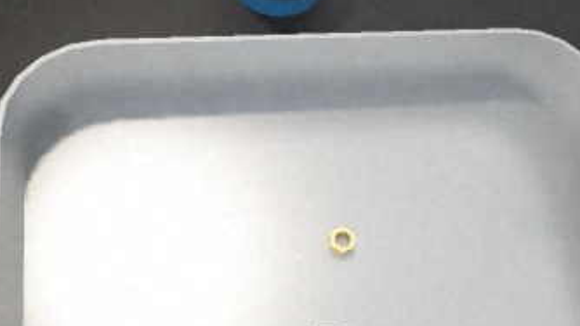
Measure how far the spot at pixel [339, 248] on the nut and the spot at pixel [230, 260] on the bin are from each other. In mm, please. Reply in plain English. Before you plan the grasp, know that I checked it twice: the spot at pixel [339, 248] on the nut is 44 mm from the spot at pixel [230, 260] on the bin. A straight line from the spot at pixel [339, 248] on the nut to the spot at pixel [230, 260] on the bin would be 44 mm long.
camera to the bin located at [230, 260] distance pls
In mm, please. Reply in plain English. The camera is separated from the bin located at [230, 260] by 302 mm.
